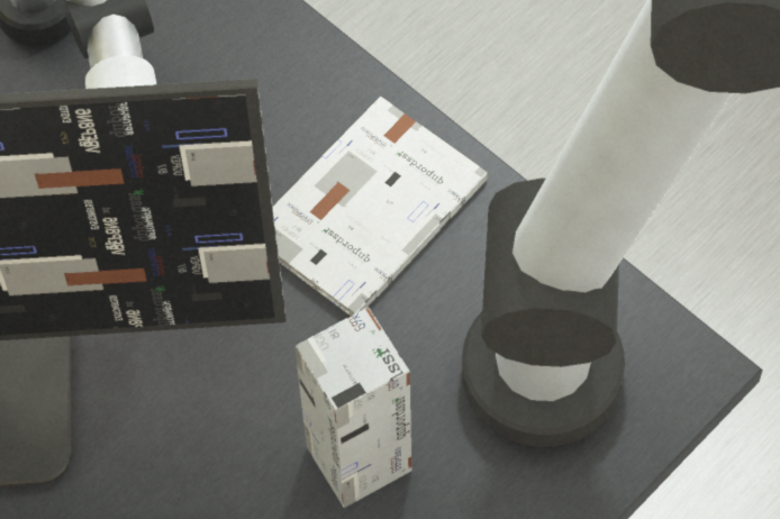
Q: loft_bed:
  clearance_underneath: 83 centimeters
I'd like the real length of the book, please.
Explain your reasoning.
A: Depth ≈ 219.4 cm
Edge pixels: (300, 278), (434, 135)
Size in the image = sqrt((434 - 300)^2 + (278 - 135)^2) = 196 px
Focal length ≈ 2390 px
Real size = depth * size in the image / focal length = 219.4 * 196 / 2390 = 18.0 cm
